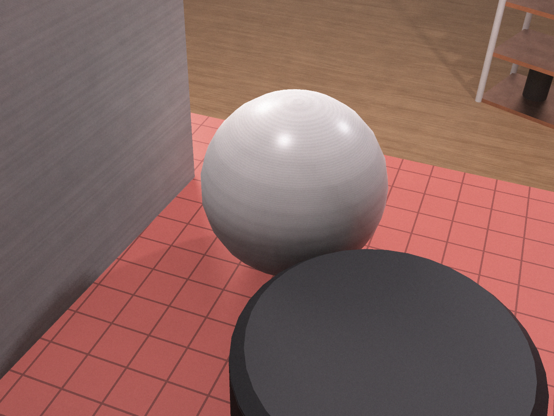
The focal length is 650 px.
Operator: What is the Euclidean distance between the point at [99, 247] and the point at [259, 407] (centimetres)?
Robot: 10.4cm
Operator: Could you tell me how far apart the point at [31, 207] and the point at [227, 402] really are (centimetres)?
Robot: 8.4cm
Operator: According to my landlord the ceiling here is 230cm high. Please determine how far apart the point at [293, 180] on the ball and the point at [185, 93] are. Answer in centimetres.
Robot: 8.5cm
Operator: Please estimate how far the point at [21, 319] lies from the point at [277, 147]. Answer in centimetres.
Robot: 9.8cm
